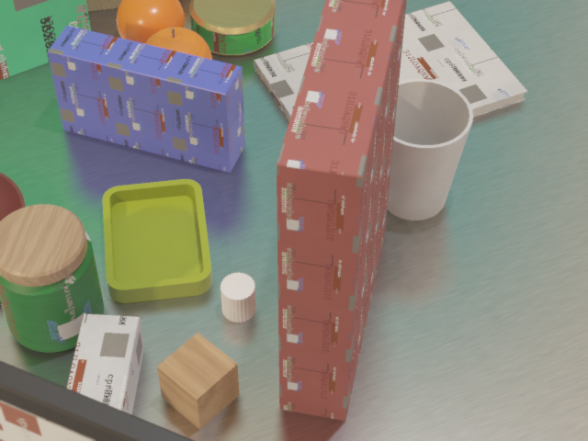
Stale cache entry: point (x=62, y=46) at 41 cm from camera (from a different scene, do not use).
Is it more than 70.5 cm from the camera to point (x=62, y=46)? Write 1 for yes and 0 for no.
1
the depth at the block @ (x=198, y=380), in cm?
85.5 cm
